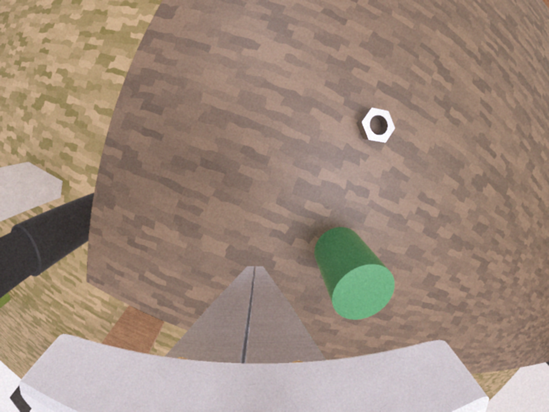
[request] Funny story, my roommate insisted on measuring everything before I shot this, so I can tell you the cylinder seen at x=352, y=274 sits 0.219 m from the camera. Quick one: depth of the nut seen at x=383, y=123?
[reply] That's 0.276 m.
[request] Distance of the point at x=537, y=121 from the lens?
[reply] It's 0.278 m away.
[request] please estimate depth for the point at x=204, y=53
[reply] Depth: 0.258 m.
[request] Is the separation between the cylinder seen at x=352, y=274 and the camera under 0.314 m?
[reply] Yep
